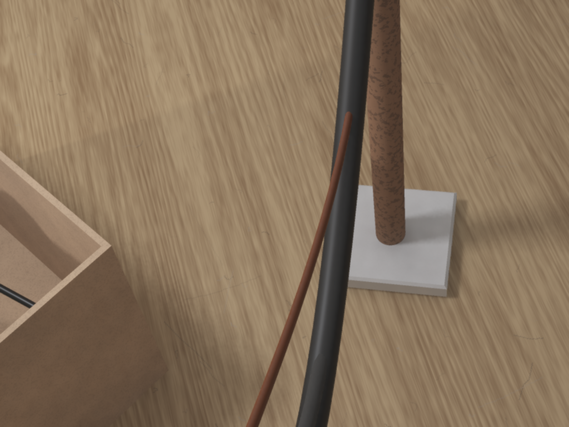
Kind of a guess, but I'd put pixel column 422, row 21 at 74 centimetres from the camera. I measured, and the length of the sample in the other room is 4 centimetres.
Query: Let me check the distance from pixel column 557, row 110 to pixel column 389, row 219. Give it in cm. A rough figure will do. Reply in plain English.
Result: Just about 19 centimetres.
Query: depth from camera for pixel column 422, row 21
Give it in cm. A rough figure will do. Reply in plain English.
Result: Pixel column 422, row 21 sits about 92 centimetres away.
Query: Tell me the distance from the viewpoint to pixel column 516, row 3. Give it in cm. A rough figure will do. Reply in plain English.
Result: About 92 centimetres.
